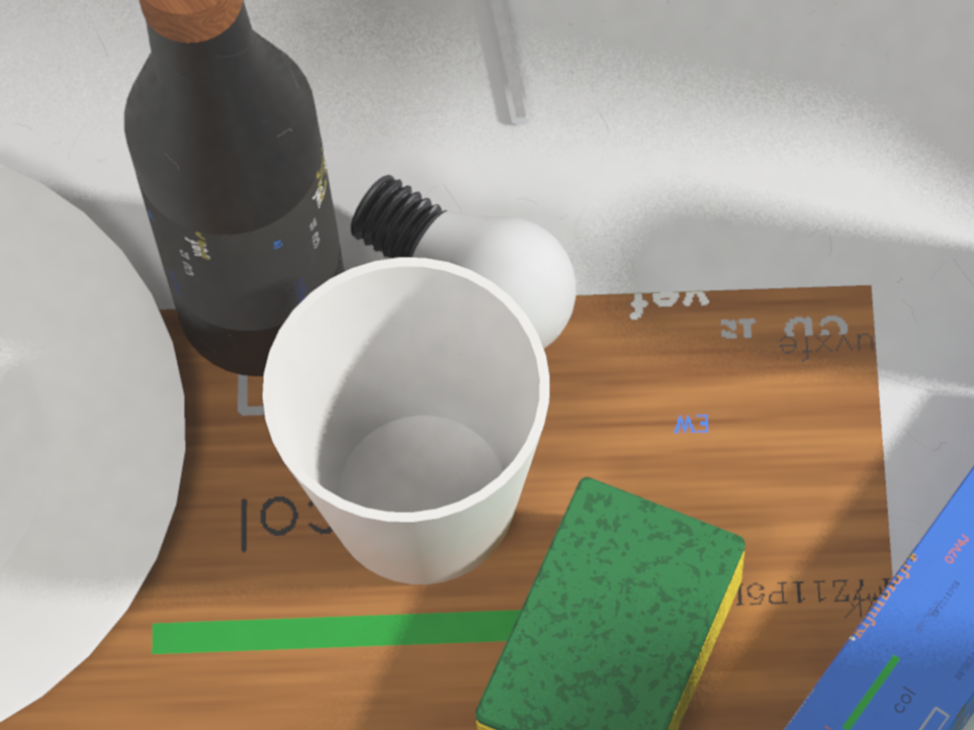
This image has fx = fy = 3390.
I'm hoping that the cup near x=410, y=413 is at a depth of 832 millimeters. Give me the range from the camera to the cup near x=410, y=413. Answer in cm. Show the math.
Actual size ~ 8.9 cm
Edge pixels: (307, 491), (534, 329)
Apparent size = sqrt((534 - 307)**2 + (491 - 329)**2) = 279 px
Depth = focal length * actual size / apparent size = 3390 * 8.9 / 279 = 108.1 cm
